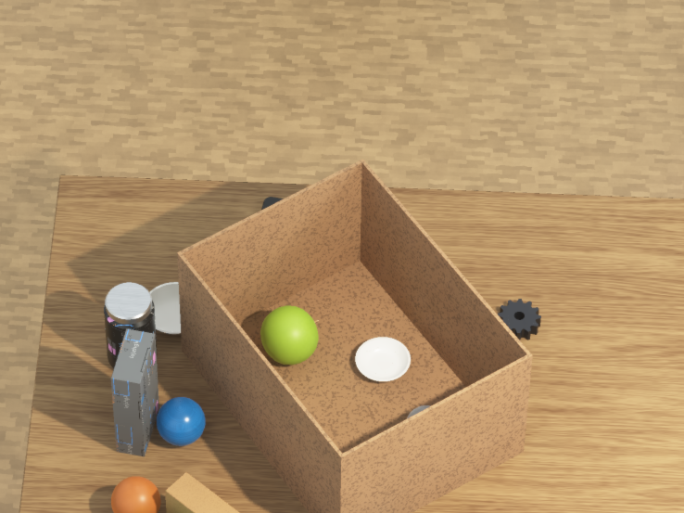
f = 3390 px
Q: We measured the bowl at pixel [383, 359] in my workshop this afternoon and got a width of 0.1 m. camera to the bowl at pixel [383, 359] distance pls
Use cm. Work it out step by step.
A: Actual size ~ 10.0 cm (as stated)
Opposite edges: (365, 341), (400, 376)
Size in the image = sqrt((400 - 365)**2 + (376 - 341)**2) = 49 px
Depth = focal length * actual size / size in the image = 3390 * 10.0 / 49 = 691.8 cm
